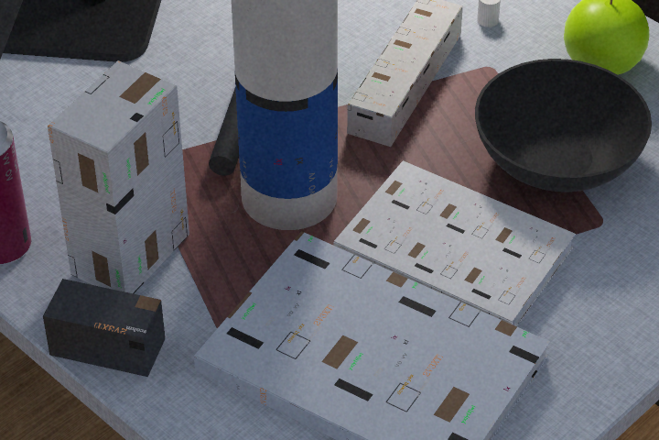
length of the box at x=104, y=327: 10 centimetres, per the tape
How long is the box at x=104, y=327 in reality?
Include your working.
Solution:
Physical size ≈ 10.0 cm, as given
No estimate is needed, so the answer is 10.0 cm.
